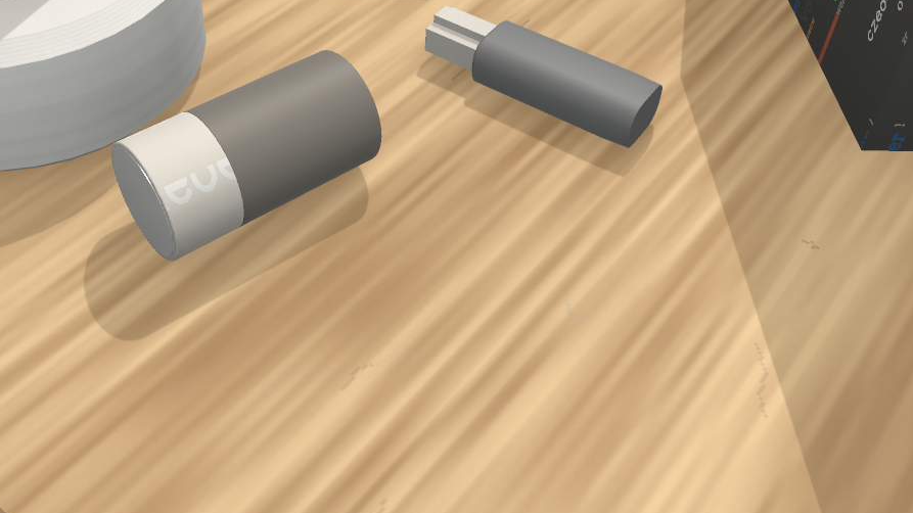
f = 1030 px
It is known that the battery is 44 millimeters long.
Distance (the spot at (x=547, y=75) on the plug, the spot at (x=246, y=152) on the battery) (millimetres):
61
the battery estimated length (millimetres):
44
